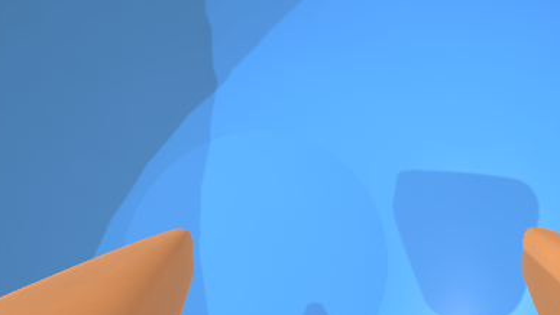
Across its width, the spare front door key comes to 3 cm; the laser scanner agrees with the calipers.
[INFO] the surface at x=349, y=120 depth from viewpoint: 20 cm.
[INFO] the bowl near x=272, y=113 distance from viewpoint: 20 cm.
